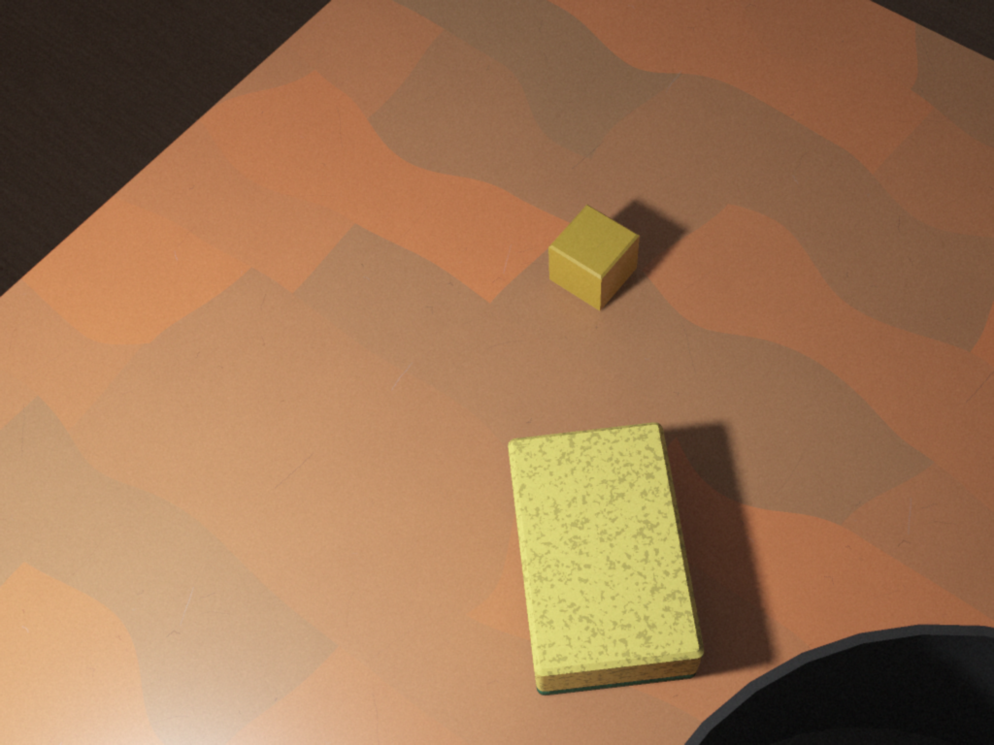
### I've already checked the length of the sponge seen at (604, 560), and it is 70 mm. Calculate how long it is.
70 mm

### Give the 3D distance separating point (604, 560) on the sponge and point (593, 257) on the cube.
about 99 mm

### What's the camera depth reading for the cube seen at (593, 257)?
about 370 mm

